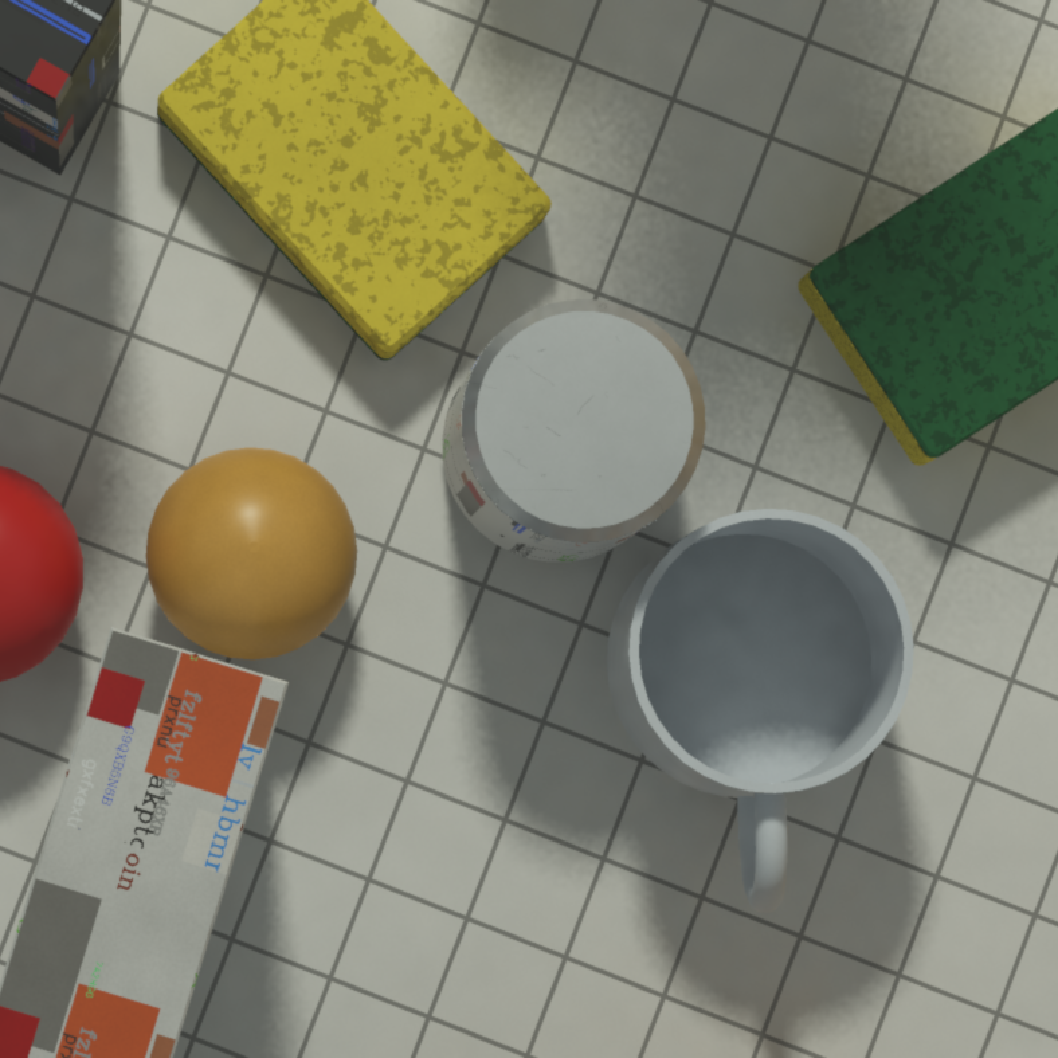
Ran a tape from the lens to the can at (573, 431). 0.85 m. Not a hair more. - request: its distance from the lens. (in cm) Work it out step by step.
Distance = 85.0 cm (as stated)
There's nothing to calculate: the depth is 85.0 cm.
